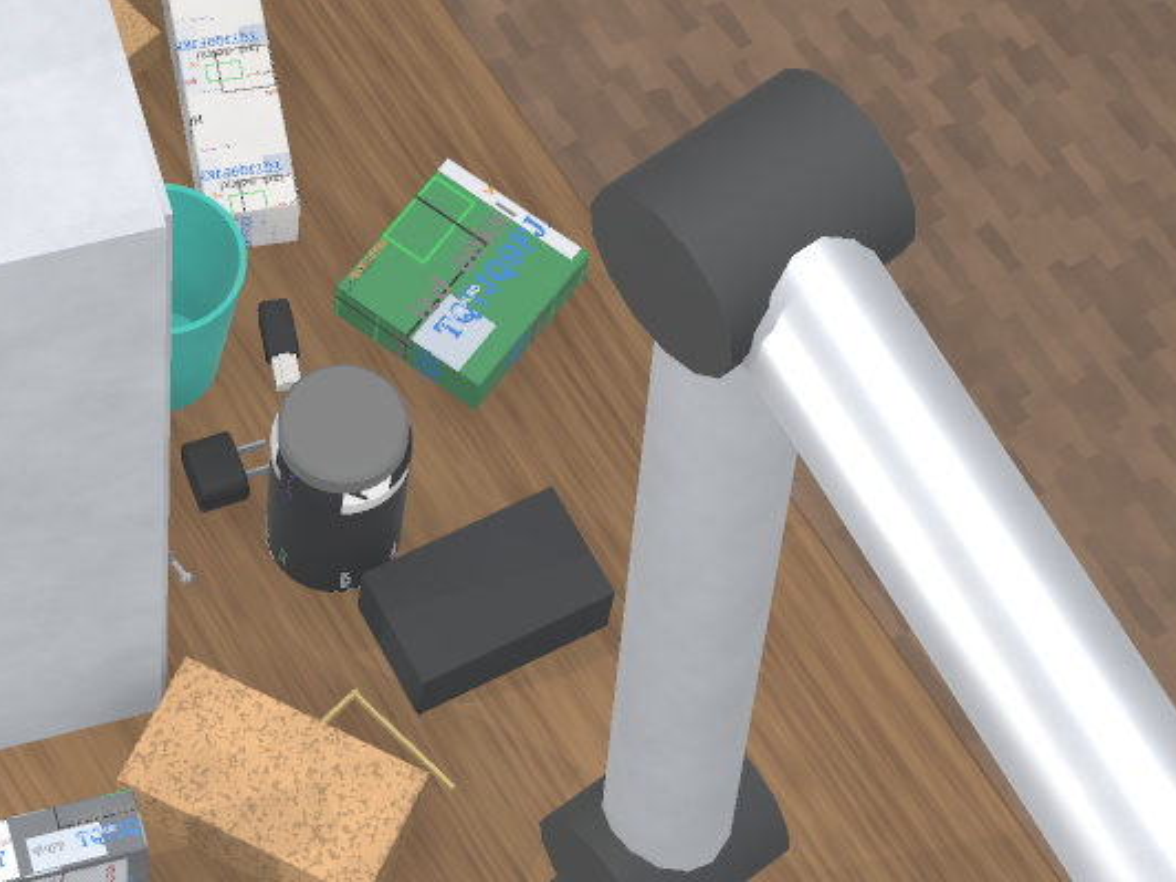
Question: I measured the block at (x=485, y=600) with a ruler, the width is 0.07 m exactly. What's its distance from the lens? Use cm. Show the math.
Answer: Actual size ≈ 7.0 cm (your figure)
Opposite edges: (454, 532), (518, 666)
Size in pixels = √((518 − 454)² + (666 − 532)²) = 148 px
Focal length ≈ 4140 px
Depth = focal length × actual size / size in pixels = 4140 × 7.0 / 148 = 195.8 cm
